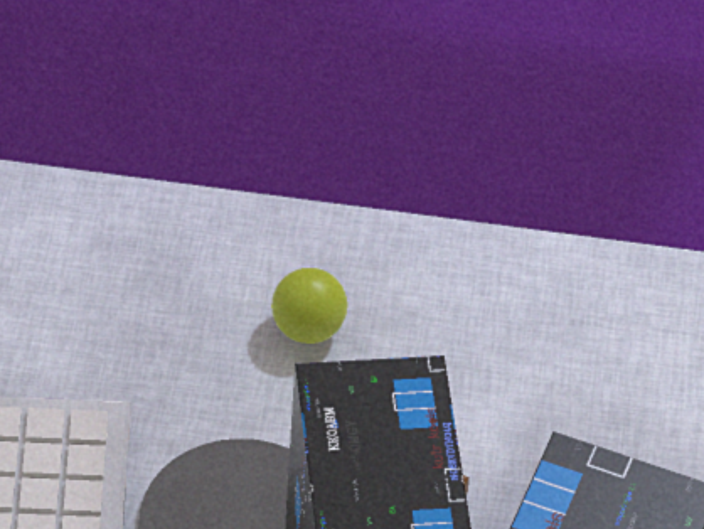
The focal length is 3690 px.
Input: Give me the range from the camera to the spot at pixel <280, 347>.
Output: roughly 1.67m
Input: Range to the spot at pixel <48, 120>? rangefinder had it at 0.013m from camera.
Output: I think there's been a mix-up: it looks like 2.05m, not 0.013m.
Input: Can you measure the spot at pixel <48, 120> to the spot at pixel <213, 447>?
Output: roughly 0.47m
